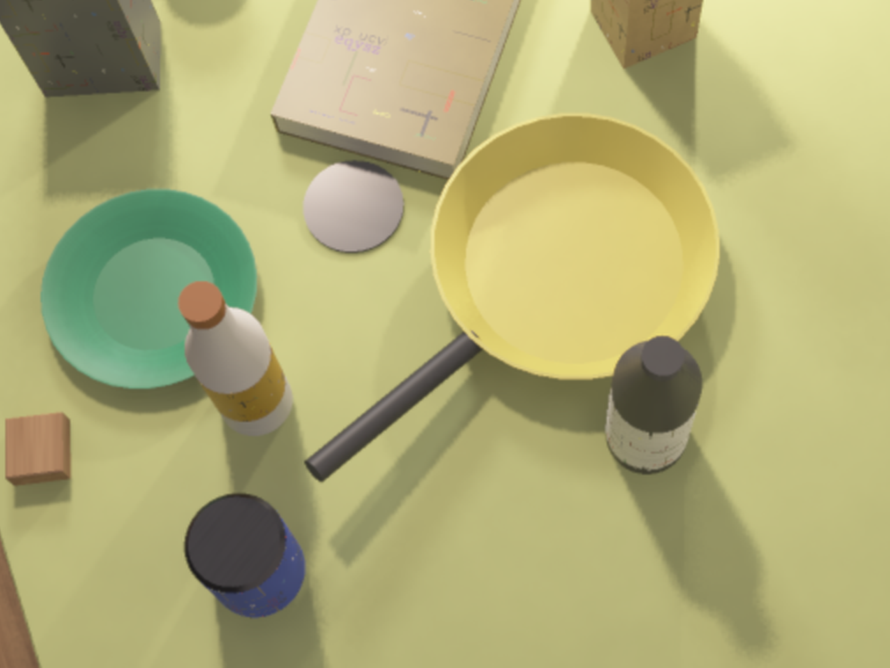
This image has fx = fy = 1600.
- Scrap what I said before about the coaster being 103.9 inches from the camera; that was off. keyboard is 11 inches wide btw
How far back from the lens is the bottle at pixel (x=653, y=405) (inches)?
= 45.6
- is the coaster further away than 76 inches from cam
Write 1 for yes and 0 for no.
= 0
